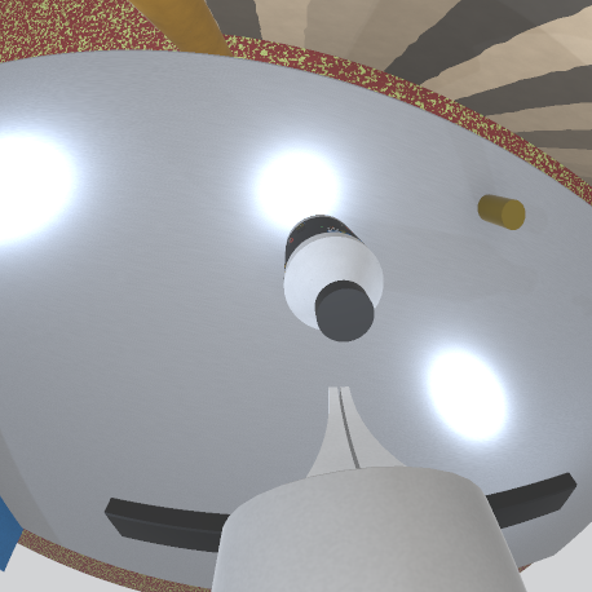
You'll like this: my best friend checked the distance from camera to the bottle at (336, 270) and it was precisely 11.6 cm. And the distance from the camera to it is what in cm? 11.6 cm
